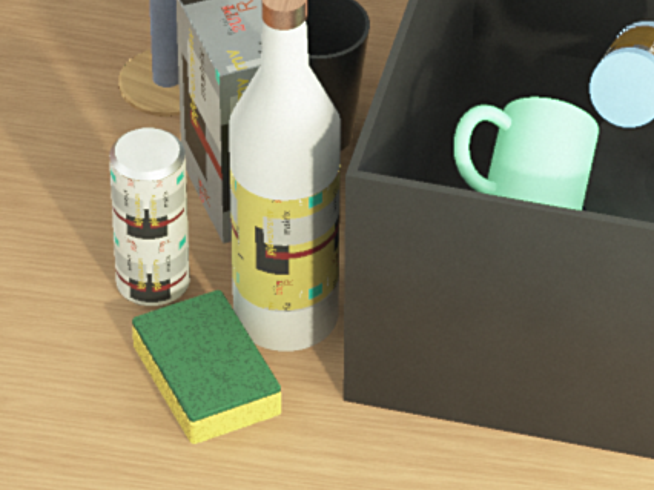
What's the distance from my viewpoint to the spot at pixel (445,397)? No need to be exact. 2.4 metres
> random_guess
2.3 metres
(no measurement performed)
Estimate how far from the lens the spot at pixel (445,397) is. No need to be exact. 2.4 metres
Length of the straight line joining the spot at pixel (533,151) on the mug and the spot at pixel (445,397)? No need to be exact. 0.2 metres
